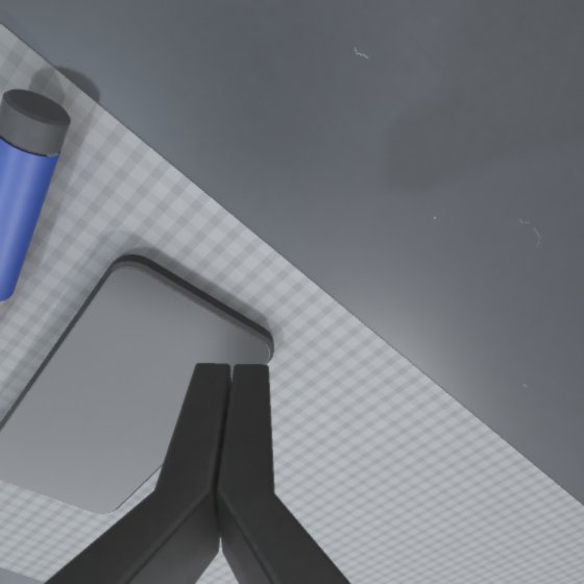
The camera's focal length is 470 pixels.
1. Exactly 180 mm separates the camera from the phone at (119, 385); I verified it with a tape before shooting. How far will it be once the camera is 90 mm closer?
90 mm
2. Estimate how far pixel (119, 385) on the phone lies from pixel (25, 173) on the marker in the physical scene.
87 mm
